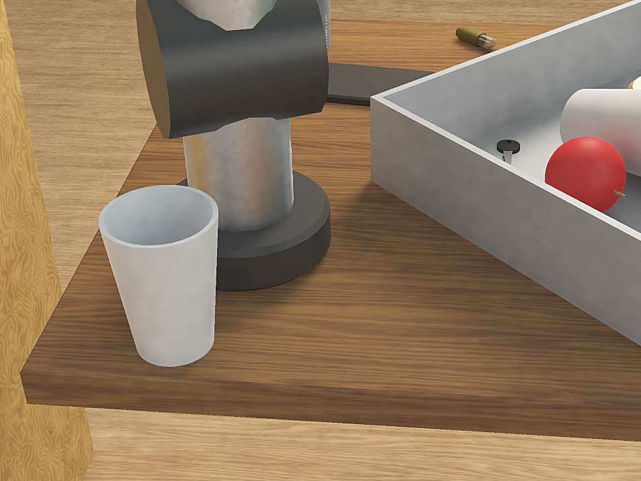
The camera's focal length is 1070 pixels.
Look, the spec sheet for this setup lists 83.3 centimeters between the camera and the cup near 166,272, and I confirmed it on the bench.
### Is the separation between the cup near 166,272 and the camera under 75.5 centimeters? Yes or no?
No.

